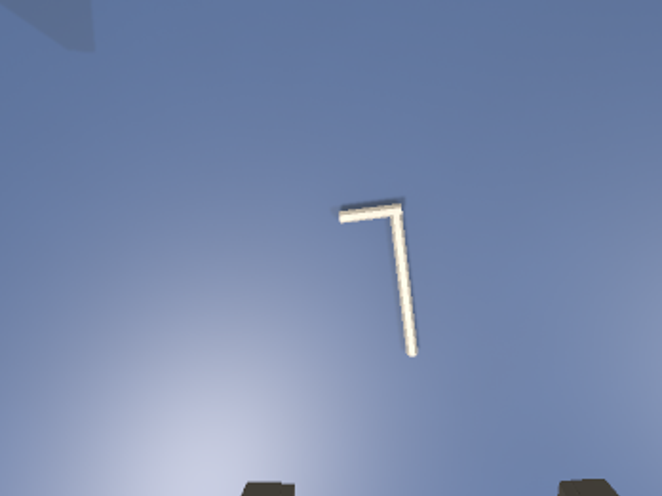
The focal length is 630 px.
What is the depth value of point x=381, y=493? 19.3 cm
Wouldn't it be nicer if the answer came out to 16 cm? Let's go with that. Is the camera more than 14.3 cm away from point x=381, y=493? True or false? True
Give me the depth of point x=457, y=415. 18.4 cm
